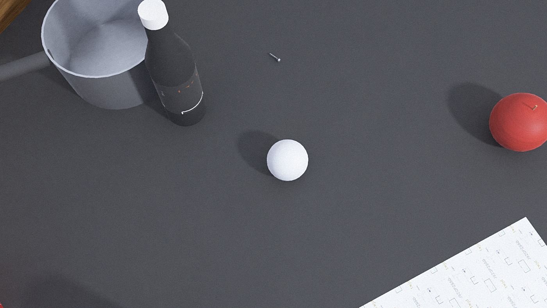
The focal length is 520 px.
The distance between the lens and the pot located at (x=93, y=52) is 81.5 cm.
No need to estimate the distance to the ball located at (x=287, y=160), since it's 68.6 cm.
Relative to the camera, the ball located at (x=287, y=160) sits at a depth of 68.6 cm.
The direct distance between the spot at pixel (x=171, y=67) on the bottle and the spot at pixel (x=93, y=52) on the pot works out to 24.9 cm.
